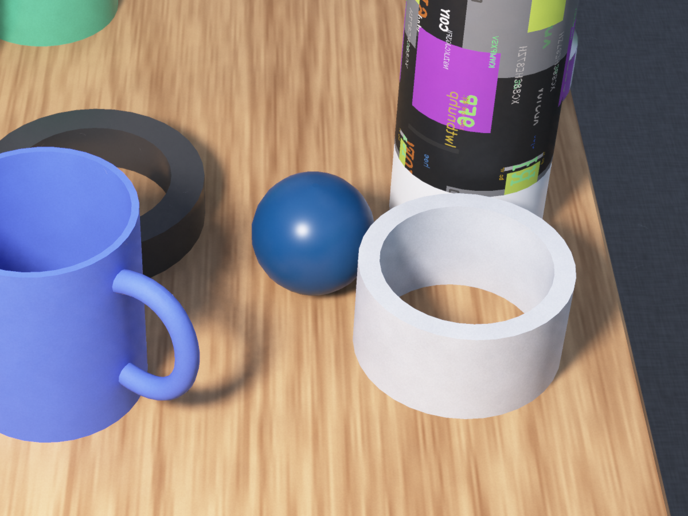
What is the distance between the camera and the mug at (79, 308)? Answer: 63.4 centimetres.
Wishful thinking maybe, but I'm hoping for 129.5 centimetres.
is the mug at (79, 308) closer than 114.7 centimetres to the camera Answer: Yes.
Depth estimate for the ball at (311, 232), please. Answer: 71.4 centimetres.
